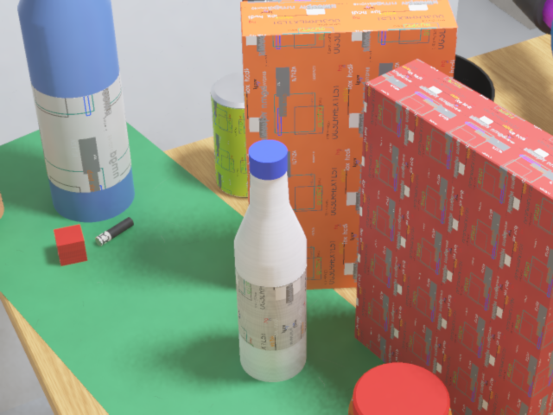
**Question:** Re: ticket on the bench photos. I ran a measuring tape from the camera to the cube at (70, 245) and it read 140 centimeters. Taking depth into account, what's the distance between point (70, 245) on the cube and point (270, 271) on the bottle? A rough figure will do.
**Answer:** 36 centimeters

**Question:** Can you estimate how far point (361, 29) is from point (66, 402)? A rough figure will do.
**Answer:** 53 centimeters

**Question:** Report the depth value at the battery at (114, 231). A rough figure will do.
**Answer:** 145 centimeters

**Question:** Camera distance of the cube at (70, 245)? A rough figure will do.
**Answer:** 140 centimeters

